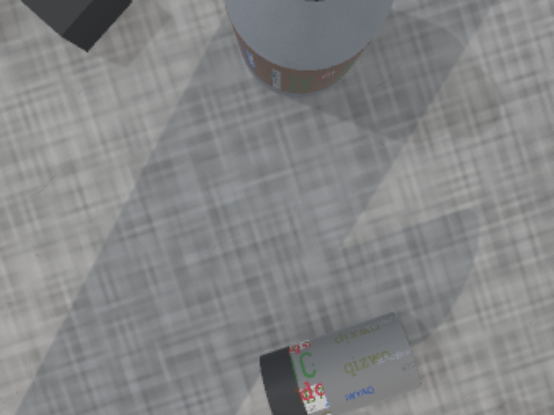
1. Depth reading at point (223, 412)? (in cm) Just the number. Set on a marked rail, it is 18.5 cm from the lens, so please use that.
18.5
